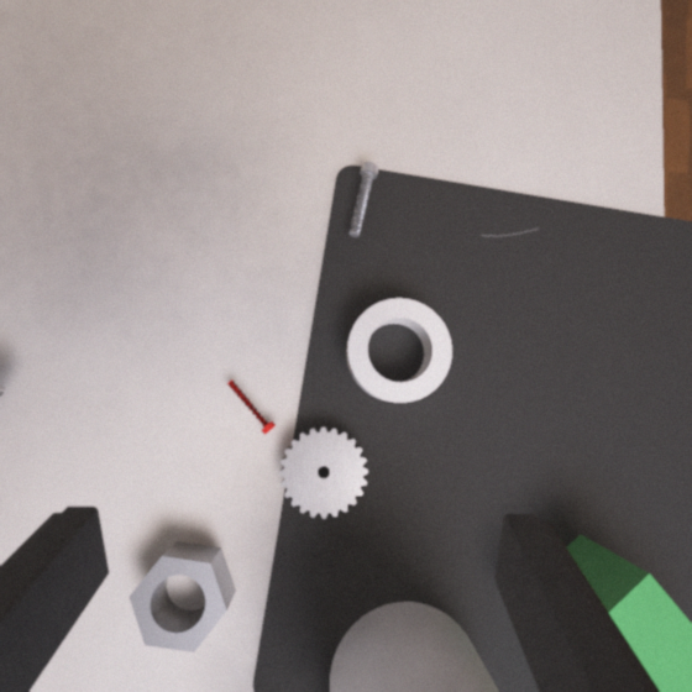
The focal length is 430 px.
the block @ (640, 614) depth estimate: 174 millimeters
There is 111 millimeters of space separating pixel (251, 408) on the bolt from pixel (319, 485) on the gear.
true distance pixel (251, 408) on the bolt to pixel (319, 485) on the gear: 111 millimeters
